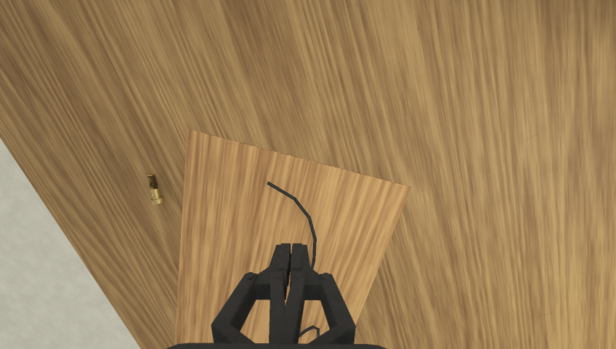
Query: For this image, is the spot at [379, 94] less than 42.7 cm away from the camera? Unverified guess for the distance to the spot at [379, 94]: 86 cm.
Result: Yes
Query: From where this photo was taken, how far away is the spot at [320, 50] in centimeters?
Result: 20.9 cm
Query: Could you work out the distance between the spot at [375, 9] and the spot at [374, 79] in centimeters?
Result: 5.1 cm
